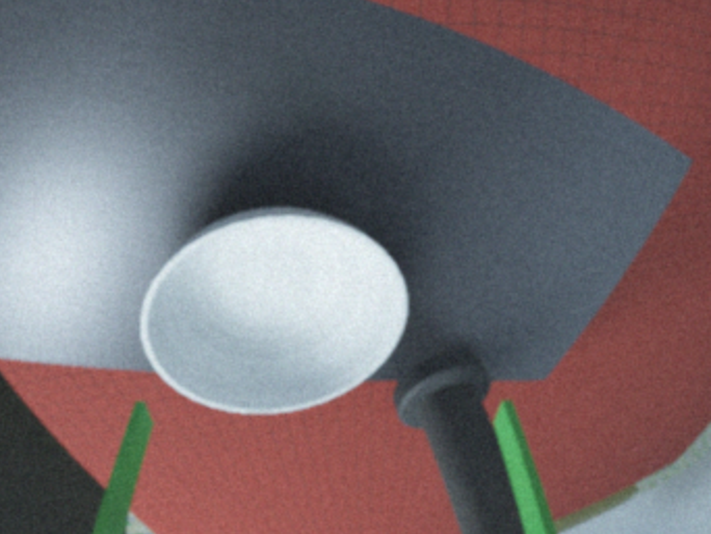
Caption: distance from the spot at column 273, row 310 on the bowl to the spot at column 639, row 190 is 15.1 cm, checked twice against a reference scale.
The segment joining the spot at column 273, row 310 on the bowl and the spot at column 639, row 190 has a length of 15.1 cm.
